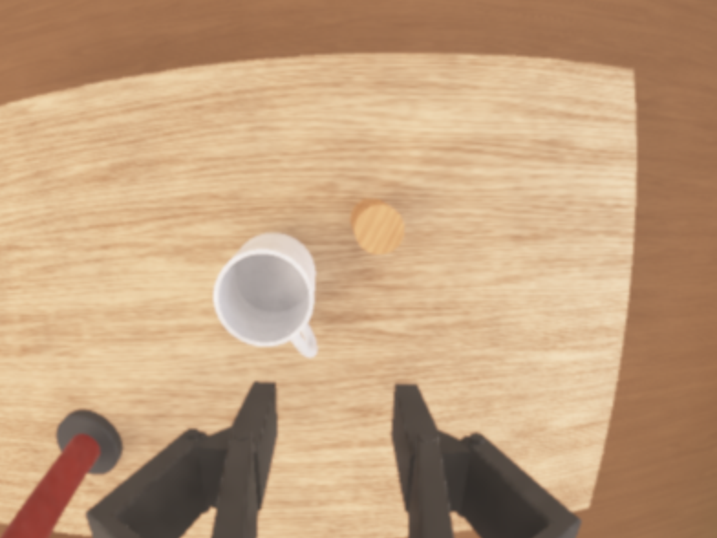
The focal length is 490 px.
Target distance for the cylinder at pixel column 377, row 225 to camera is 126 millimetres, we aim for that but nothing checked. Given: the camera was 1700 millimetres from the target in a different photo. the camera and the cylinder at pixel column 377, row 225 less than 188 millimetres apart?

no

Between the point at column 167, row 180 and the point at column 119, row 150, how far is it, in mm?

63

